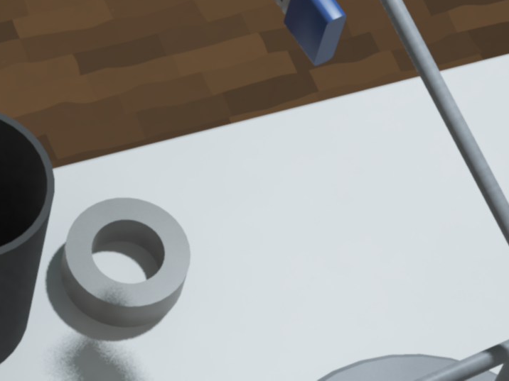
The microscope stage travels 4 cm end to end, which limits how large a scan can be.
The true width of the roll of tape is 5 cm.
